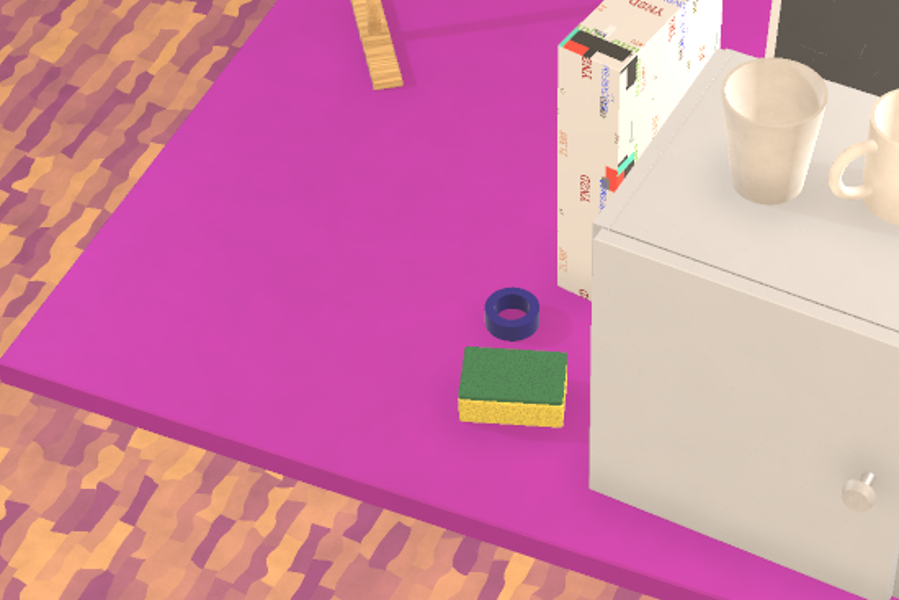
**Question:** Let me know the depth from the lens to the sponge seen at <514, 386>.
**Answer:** In camera coordinates, the sponge seen at <514, 386> has a depth of 2.11 metres.

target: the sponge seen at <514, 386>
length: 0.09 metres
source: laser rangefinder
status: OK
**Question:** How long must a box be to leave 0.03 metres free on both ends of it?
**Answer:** Going by the figure you gave, it's 0.15 metres.

